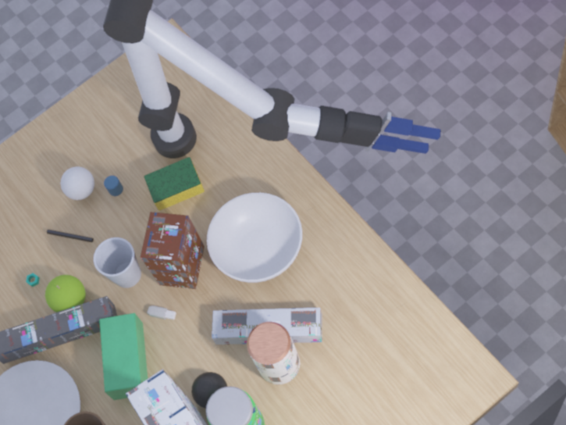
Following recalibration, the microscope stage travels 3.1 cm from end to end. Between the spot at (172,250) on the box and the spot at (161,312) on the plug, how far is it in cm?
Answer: about 14 centimeters
